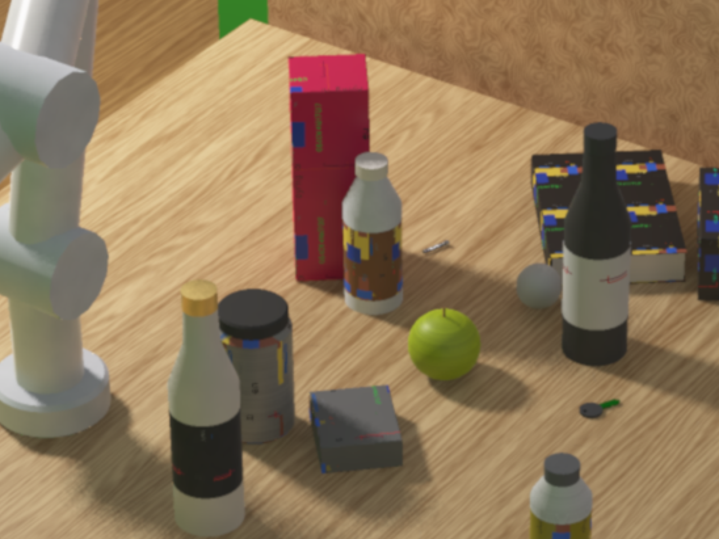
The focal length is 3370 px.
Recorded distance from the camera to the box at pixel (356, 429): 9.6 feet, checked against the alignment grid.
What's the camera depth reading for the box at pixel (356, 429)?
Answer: 9.6 feet
